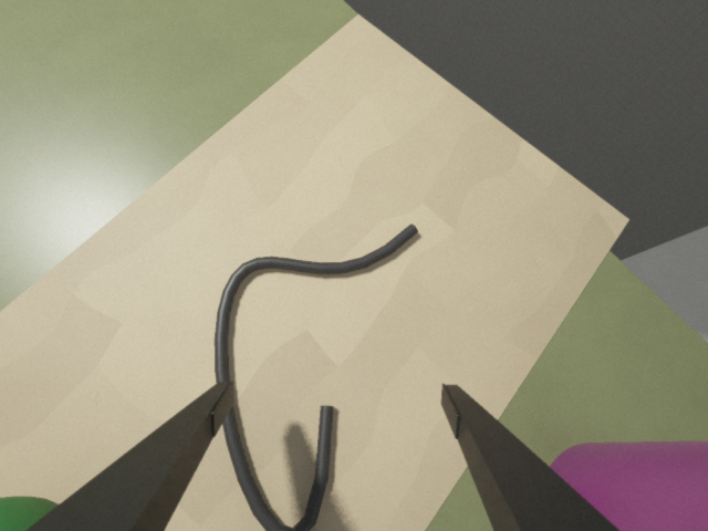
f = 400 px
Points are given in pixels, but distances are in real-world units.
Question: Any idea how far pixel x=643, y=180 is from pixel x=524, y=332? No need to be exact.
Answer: 51 centimeters

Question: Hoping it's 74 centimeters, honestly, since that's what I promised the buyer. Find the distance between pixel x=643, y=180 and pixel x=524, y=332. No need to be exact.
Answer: 51 centimeters

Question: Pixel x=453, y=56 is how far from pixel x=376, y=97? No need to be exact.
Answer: 53 centimeters

